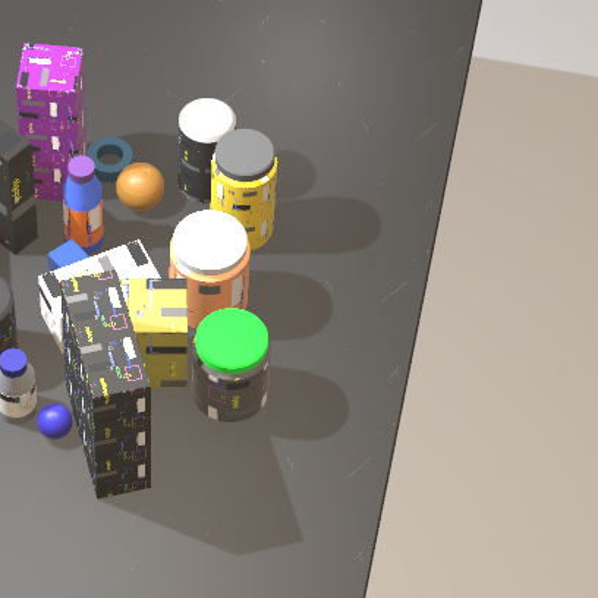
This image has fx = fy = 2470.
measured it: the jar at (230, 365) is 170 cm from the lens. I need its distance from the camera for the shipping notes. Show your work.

Depth = 170.0 cm (given)
There's nothing to calculate: the depth is 170.0 cm.
